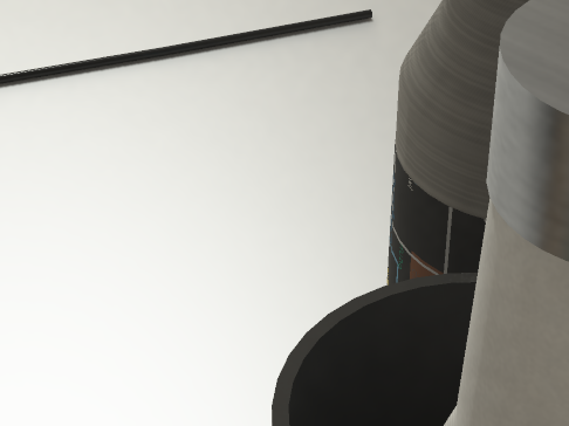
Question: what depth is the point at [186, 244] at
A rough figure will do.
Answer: 20 in

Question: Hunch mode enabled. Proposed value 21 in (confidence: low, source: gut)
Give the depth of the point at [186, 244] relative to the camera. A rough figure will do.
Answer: 20 in

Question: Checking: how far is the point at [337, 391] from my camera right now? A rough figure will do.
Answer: 13 in

